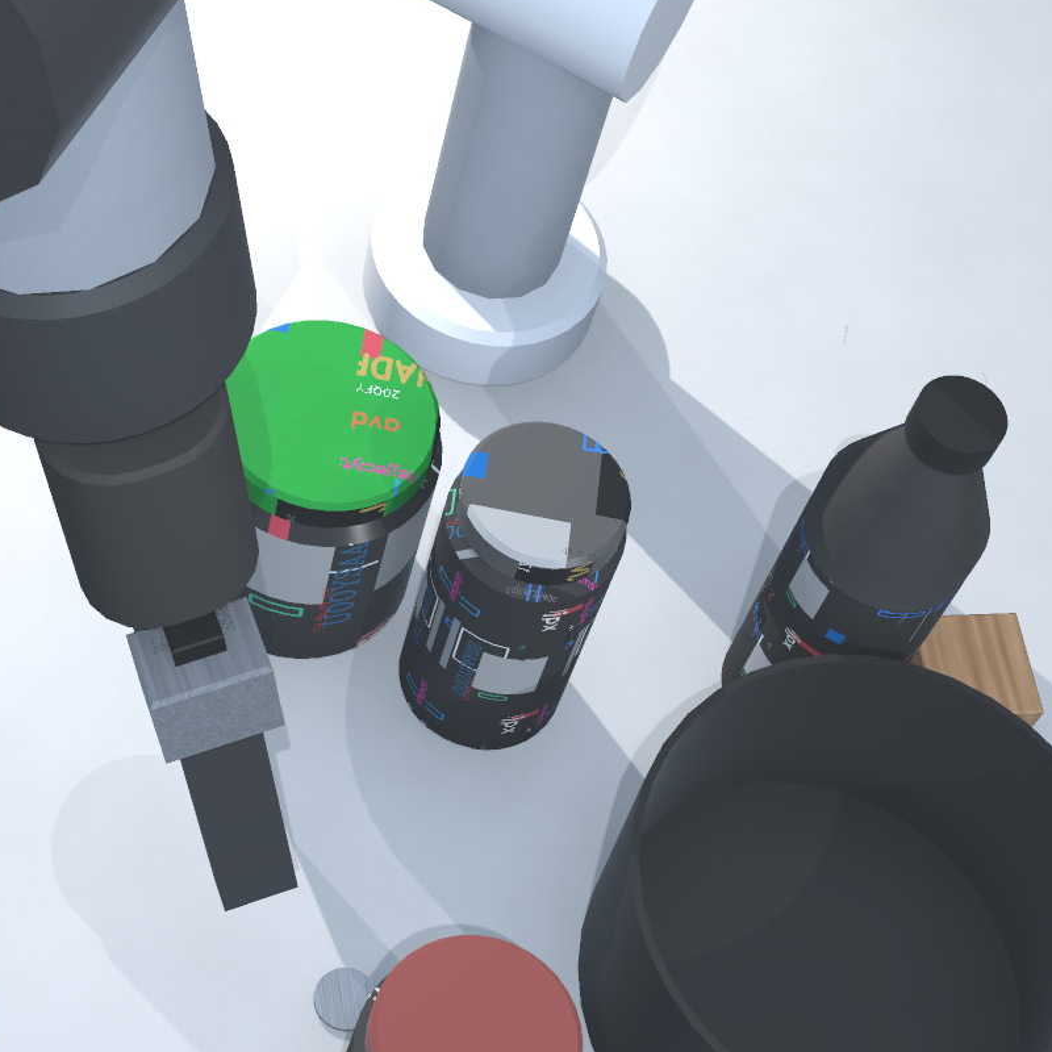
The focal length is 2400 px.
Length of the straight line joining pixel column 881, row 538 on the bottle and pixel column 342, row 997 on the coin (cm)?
24 centimetres
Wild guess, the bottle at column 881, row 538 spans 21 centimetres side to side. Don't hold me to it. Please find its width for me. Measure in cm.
6 centimetres
